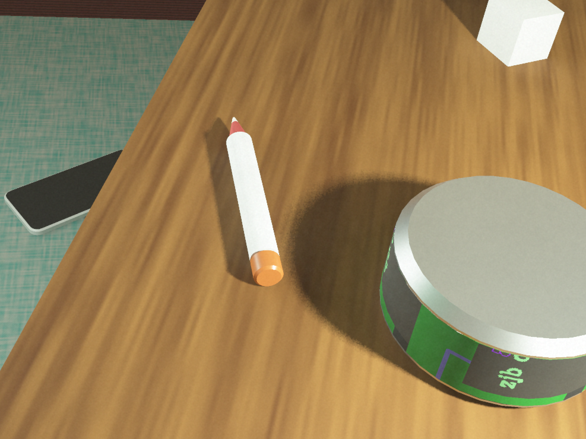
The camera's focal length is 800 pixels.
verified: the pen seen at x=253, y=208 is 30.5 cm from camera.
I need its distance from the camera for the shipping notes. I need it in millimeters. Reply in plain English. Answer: 305 millimeters from the camera.
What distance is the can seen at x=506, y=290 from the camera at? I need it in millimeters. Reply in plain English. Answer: Depth: 254 millimeters.
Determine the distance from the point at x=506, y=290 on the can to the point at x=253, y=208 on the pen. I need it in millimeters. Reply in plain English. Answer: Straight line: 102 millimeters.
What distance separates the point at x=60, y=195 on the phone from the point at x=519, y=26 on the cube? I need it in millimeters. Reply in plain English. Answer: I get 599 millimeters.
